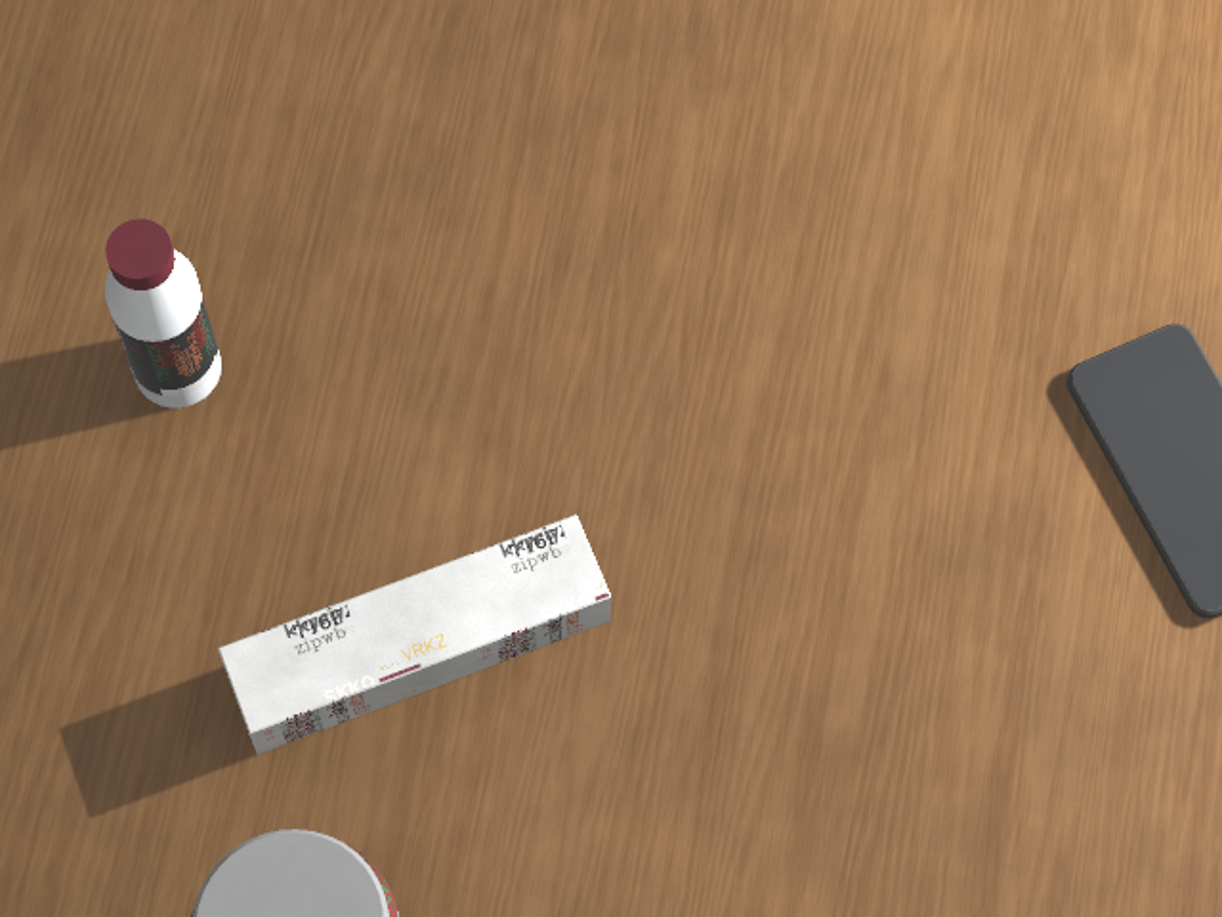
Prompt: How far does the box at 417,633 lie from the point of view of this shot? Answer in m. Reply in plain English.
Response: Relative to the camera, the box at 417,633 sits at a depth of 1.4 metres.

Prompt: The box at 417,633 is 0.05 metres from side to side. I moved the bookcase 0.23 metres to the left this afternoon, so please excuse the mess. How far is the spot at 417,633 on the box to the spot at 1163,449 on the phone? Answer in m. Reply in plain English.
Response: Measured point to point, the spot at 417,633 on the box and the spot at 1163,449 on the phone are 0.36 metres apart.

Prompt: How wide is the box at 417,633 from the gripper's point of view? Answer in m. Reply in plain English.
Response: Width-wise, the box at 417,633 comes in at 0.05 metres.

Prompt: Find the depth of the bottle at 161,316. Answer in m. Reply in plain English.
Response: In camera coordinates, the bottle at 161,316 has a depth of 1.34 metres.

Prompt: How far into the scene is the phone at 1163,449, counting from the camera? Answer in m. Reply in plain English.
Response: The camera depth at the phone at 1163,449 is 1.42 metres.

